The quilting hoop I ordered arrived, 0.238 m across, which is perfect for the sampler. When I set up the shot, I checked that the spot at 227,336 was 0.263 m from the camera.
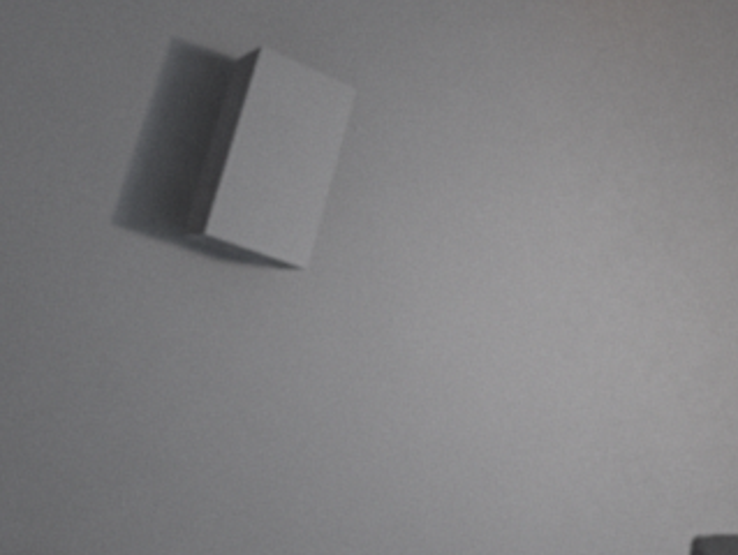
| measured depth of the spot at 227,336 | 0.263 m |
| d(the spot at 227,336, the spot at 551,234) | 0.127 m |
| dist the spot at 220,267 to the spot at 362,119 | 0.067 m |
